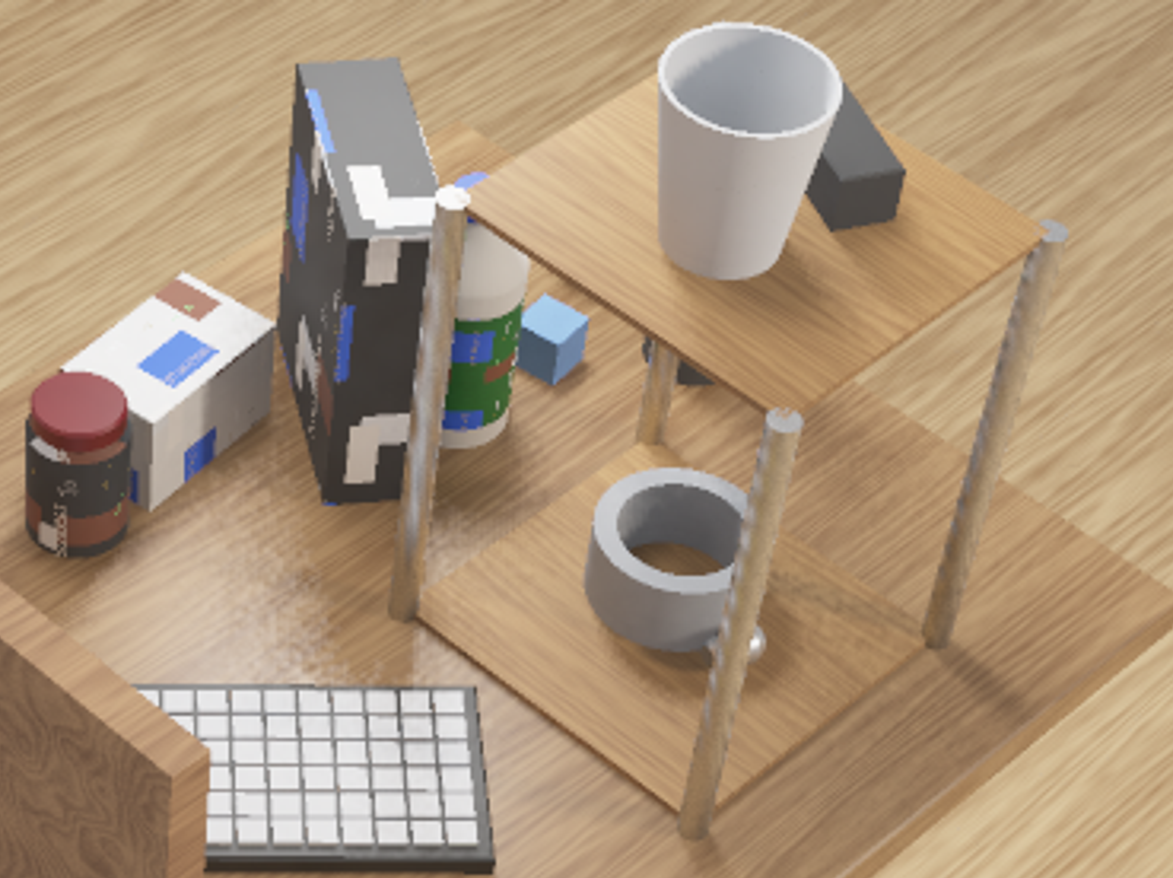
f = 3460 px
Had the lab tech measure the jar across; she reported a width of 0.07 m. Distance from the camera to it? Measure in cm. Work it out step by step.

Actual size ≈ 7.0 cm (from the question)
Edges: (27, 466), (128, 466)
Apparent size = 128 − 27 = 101 px
Distance from the camera = focal length × actual size ÷ apparent size = 3460 × 7.0 ÷ 101 = 239.8 cm
